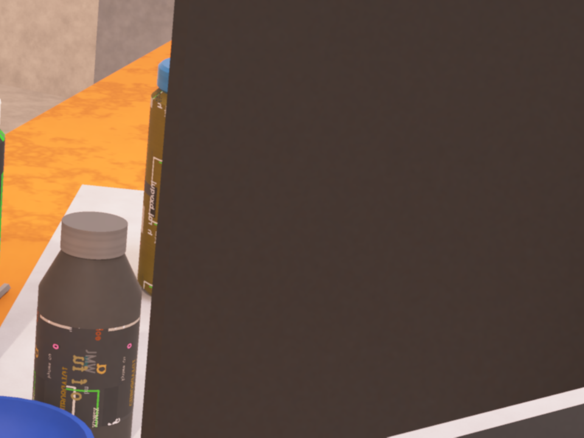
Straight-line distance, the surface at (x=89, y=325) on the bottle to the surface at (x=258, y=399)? about 17.2 cm
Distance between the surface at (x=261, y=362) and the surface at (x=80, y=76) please about 447 cm
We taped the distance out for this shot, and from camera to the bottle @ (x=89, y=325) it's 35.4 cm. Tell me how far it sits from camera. 35.4 cm
